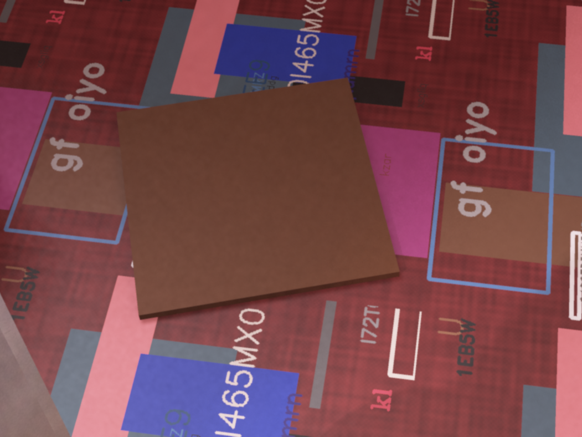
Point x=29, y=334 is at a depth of 42.8 centimeters.
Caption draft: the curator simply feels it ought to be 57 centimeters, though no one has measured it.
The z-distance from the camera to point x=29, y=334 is 42.8 centimeters.
